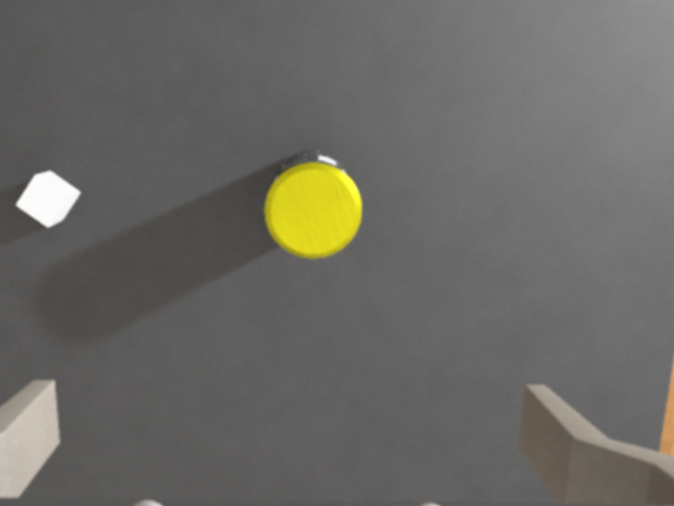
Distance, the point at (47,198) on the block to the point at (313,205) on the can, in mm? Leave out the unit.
236
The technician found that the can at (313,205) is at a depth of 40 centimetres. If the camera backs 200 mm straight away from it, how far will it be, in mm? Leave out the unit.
600
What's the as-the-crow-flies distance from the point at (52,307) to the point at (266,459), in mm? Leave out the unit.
248
